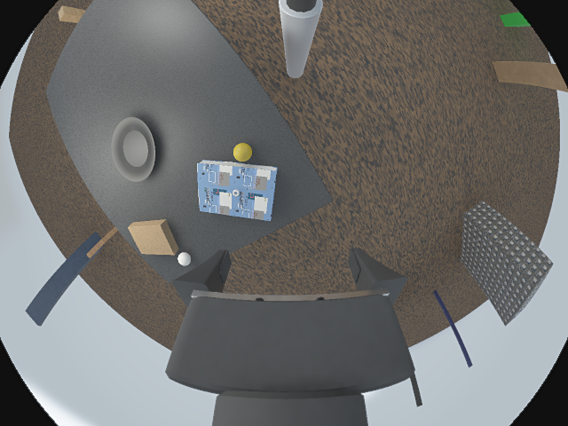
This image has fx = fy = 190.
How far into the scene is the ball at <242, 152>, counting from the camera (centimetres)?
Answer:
37 cm
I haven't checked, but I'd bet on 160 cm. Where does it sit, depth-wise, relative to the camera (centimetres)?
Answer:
37 cm
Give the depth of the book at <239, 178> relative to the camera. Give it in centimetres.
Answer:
40 cm
